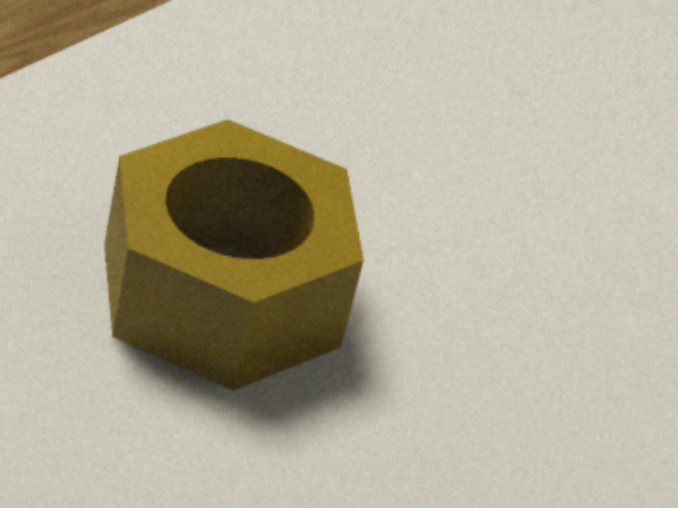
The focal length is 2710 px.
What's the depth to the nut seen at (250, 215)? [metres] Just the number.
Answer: 0.46
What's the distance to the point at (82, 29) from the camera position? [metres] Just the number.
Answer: 1.592
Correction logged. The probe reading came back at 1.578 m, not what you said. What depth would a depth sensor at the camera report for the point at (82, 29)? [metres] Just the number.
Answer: 1.578
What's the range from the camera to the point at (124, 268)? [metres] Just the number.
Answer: 0.43
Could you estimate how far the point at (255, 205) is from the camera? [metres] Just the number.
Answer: 0.454
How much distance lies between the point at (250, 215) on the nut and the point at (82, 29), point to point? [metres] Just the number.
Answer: 1.137
